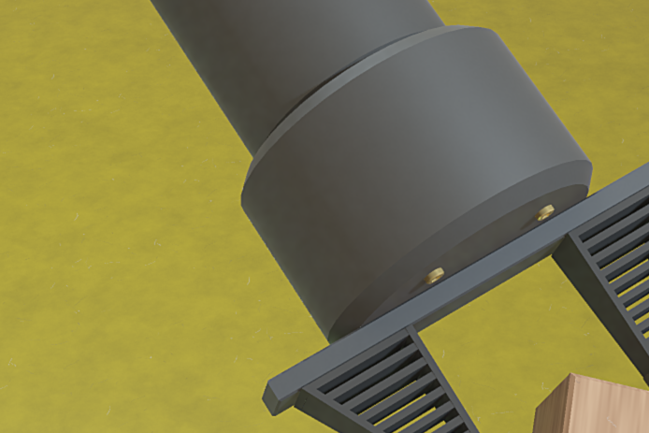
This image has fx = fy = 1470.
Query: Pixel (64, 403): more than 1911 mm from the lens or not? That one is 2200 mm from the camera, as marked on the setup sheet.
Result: yes
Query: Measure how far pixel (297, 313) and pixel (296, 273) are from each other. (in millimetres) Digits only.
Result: 2007
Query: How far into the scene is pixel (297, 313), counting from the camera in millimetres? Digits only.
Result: 2365
